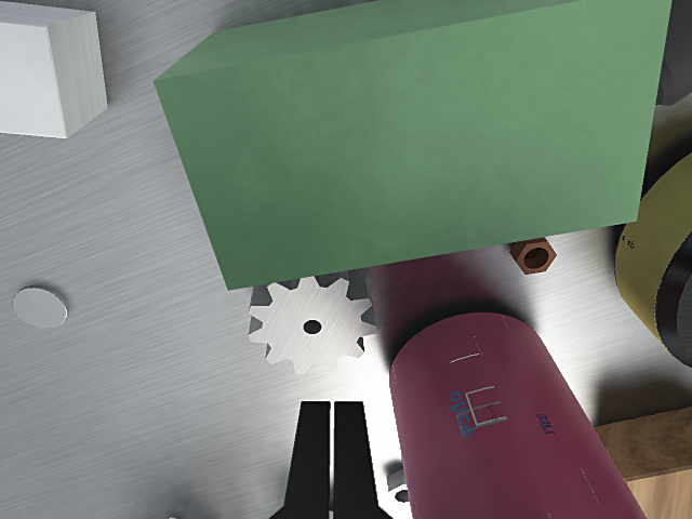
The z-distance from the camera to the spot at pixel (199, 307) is 18.9 centimeters.
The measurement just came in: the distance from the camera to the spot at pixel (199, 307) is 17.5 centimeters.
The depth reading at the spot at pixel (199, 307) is 17.5 centimeters.
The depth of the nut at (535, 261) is 17 centimeters.
